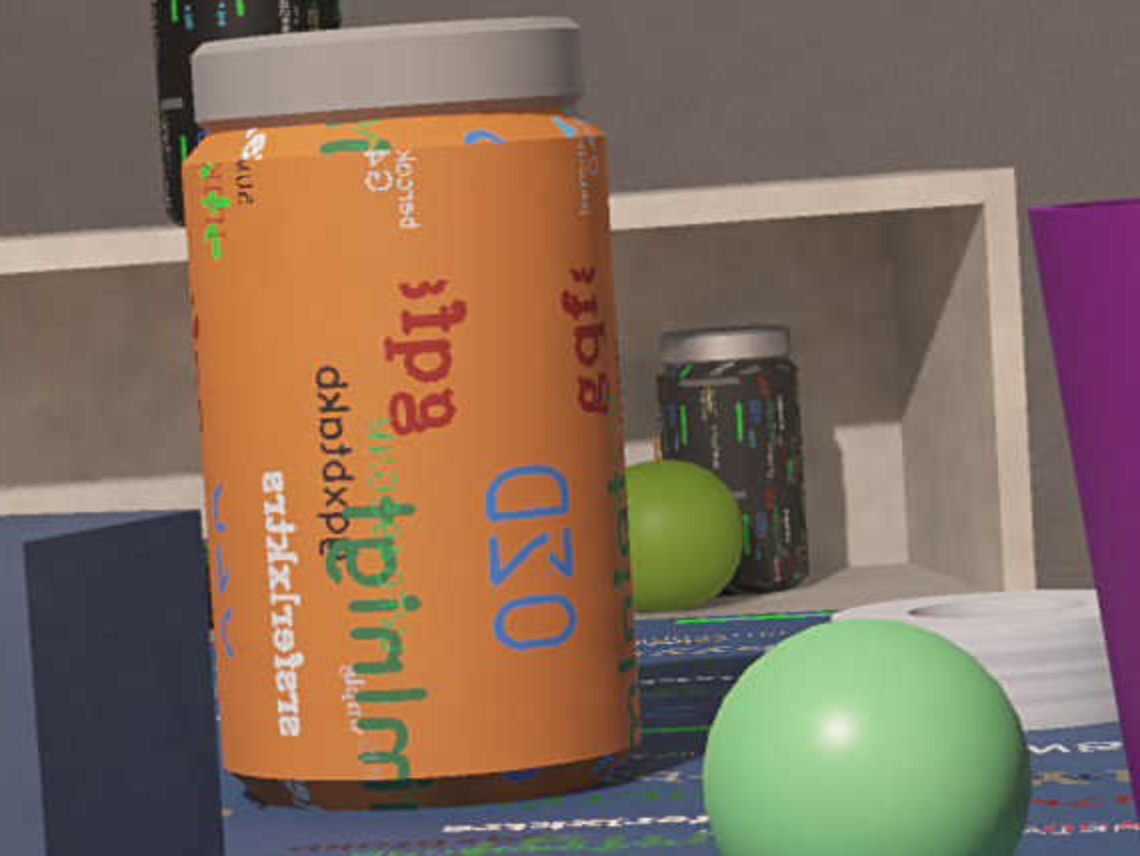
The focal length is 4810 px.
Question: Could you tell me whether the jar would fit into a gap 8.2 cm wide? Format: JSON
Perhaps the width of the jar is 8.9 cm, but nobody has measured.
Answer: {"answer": true}

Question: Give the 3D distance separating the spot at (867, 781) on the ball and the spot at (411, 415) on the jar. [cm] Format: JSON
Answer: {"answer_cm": 18.9}

